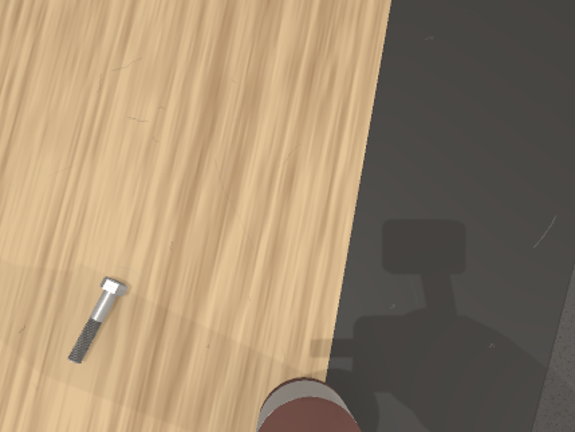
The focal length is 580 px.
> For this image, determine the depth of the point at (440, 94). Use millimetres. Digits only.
366
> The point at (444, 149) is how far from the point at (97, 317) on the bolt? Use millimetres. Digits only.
228
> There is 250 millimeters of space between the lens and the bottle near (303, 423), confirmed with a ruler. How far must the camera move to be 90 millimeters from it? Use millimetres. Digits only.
160
